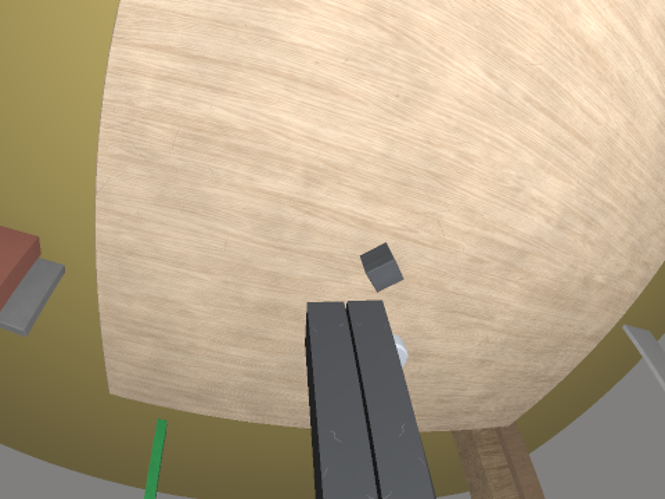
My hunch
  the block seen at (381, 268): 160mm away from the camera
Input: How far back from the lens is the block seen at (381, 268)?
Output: 355mm, roughly.
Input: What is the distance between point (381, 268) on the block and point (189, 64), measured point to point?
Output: It's about 260mm.
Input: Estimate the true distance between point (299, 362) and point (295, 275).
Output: roughly 161mm
